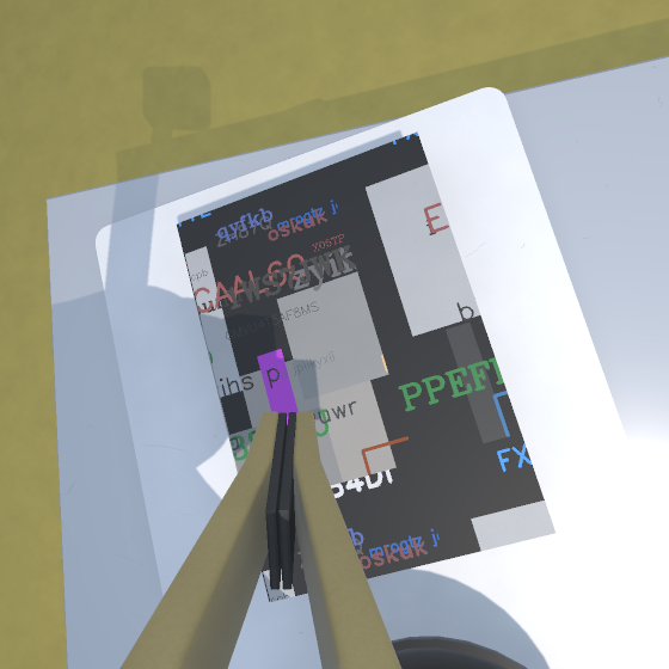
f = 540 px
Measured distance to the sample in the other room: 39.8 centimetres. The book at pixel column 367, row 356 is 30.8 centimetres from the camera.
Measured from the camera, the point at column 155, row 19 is 175.3 centimetres away.
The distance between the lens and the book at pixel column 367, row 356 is 30.8 centimetres.
